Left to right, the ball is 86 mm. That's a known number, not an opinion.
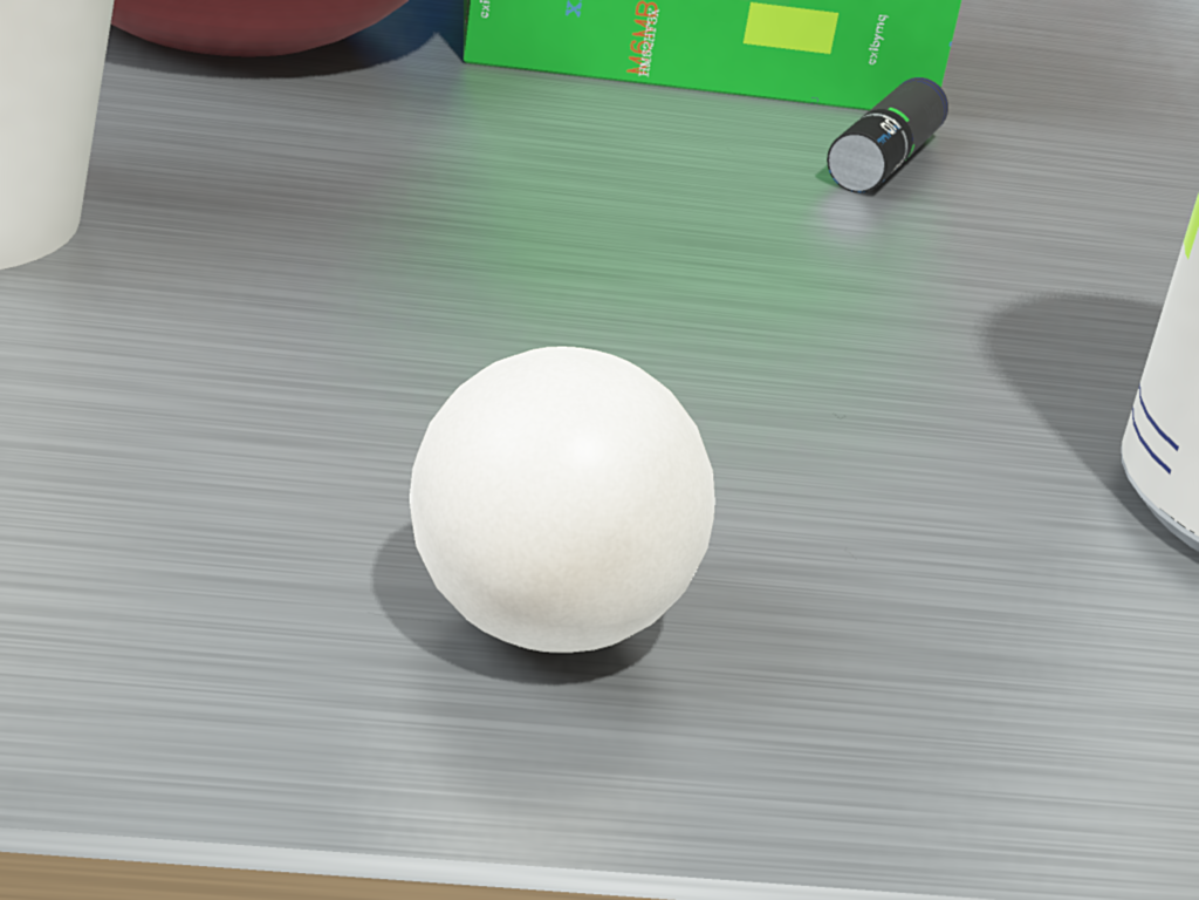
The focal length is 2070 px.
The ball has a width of 86 mm.
